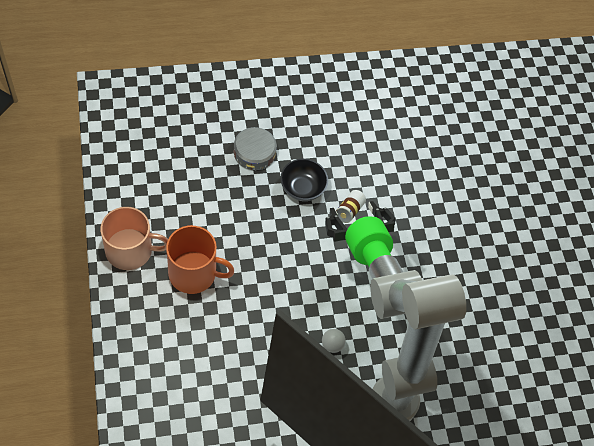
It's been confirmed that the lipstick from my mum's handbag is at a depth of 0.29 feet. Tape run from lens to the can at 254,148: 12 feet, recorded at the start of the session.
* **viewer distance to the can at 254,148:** 12 feet
